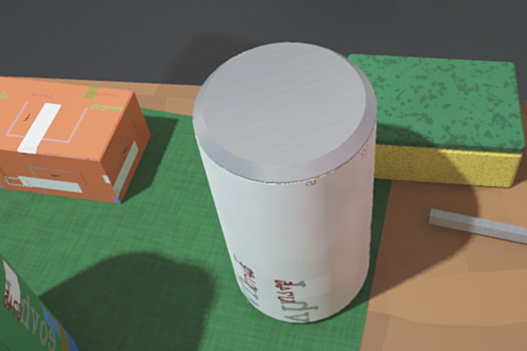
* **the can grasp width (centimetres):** 6.1
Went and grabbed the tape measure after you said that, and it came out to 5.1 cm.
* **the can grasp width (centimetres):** 5.1
